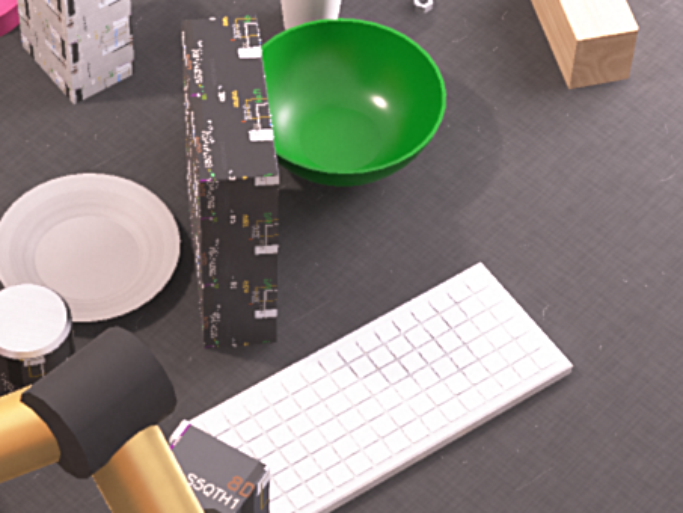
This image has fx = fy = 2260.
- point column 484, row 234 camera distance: 201 centimeters
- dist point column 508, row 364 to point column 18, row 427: 54 centimeters
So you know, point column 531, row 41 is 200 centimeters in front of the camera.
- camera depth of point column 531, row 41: 200 centimeters
